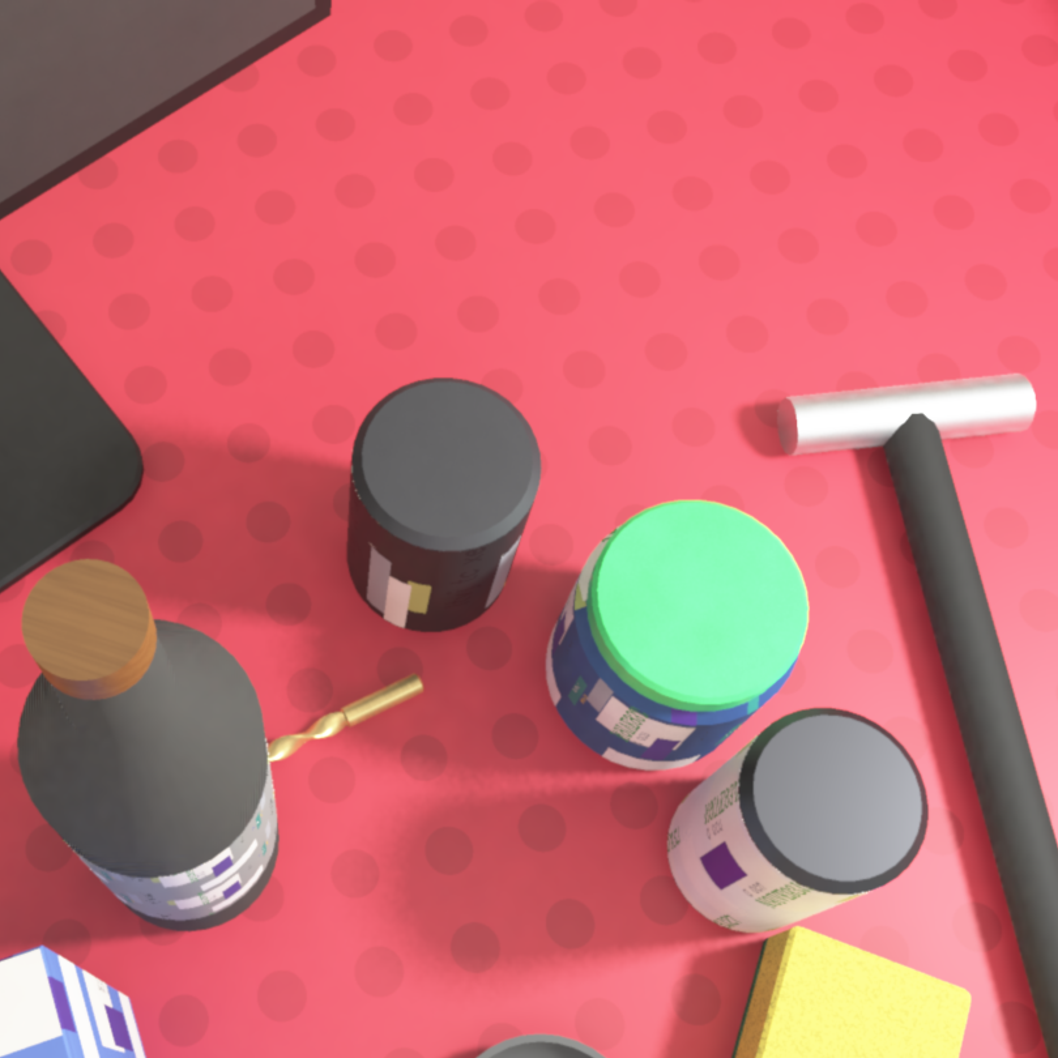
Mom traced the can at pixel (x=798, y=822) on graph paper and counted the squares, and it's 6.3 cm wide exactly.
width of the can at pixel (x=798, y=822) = 6.3 cm.
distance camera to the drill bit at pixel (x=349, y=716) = 63.6 cm.
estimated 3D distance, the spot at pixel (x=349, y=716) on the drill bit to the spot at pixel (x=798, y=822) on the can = 20 cm.
